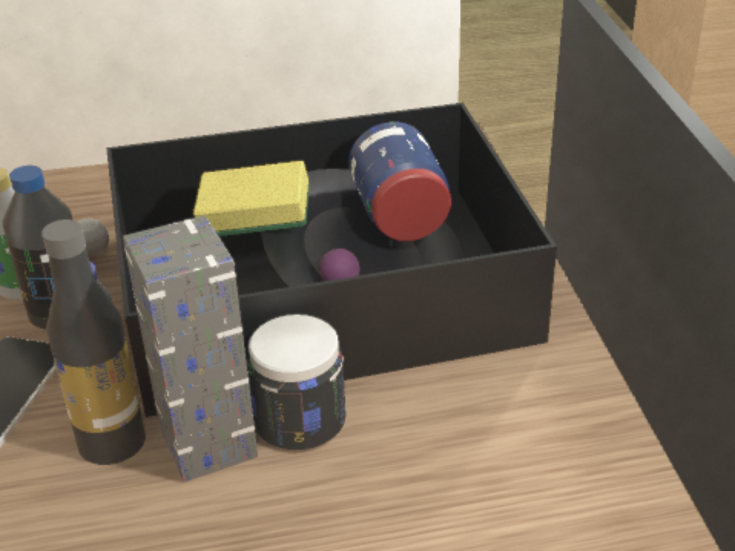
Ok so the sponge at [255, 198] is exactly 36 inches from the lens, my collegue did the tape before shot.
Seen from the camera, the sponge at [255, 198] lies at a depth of 36 inches.
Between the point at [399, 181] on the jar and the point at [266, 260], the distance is 7 inches.
